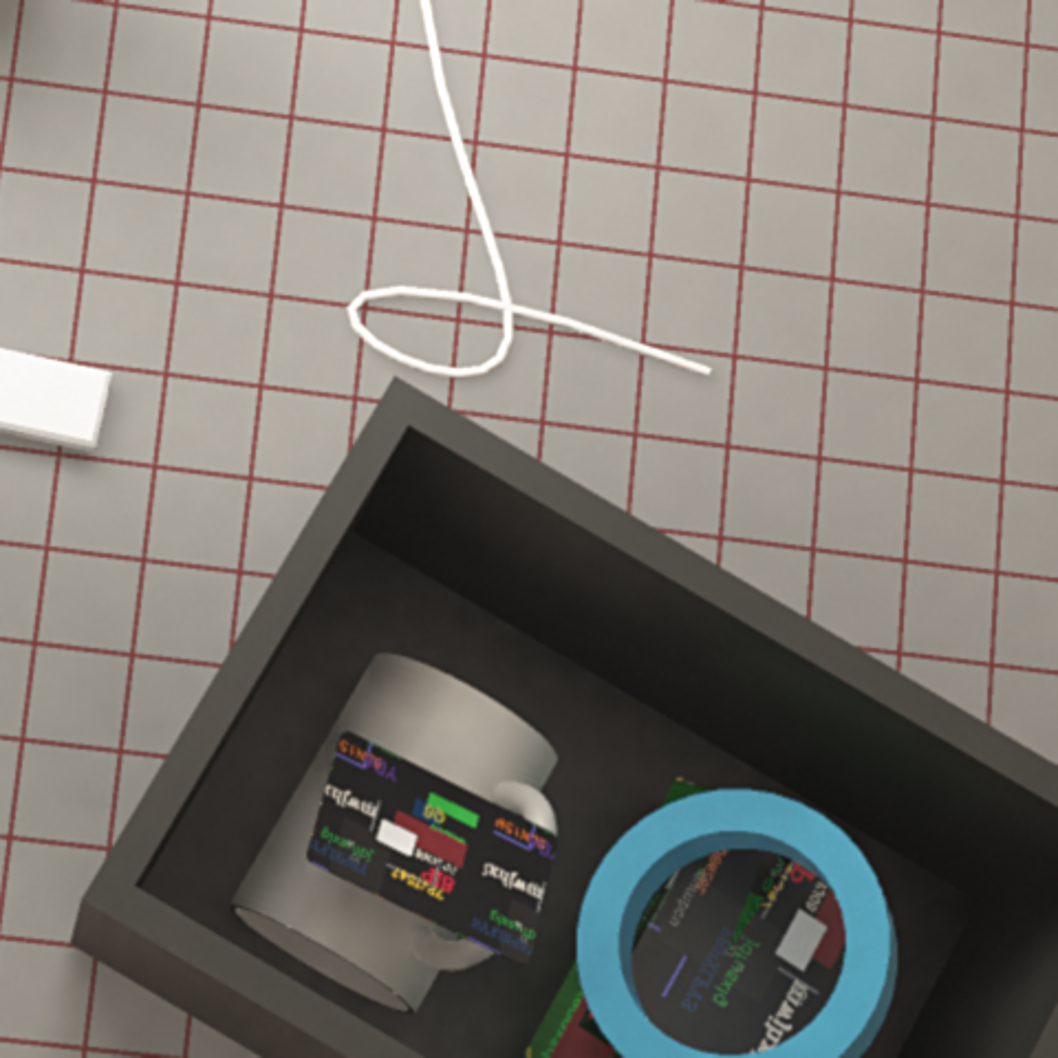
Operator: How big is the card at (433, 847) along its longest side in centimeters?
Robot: around 8.5 cm
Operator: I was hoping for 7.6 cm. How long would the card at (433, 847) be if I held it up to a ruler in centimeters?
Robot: around 8.5 cm
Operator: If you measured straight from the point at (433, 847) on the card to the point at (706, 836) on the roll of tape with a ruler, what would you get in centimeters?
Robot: around 9.2 cm
